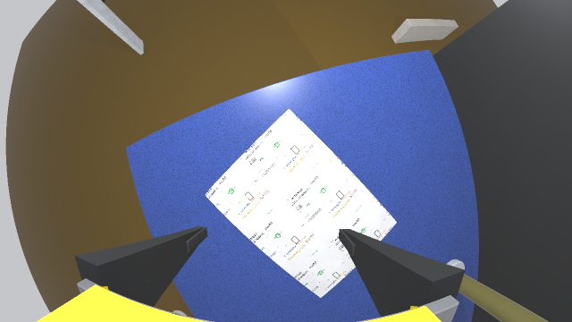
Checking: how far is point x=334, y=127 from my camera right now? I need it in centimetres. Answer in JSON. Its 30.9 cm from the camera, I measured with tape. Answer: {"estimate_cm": 30.9}
